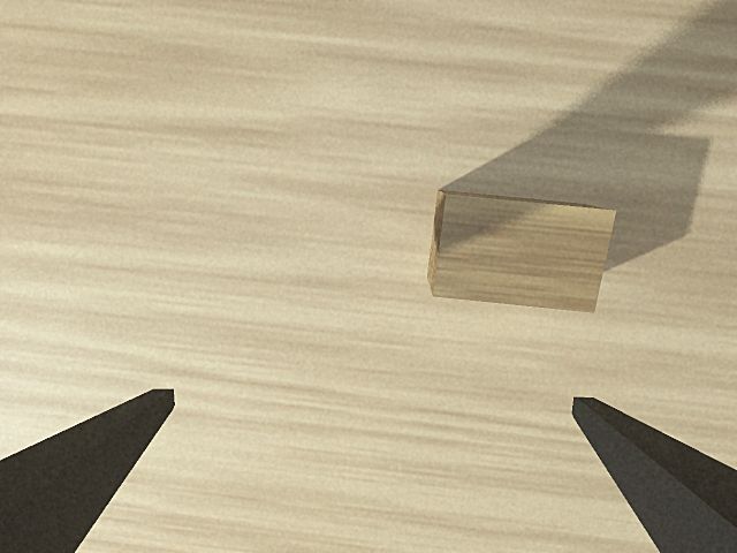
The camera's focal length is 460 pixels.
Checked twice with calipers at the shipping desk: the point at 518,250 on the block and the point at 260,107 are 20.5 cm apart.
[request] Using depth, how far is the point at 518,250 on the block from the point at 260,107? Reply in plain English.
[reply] Straight line: 20.5 cm.
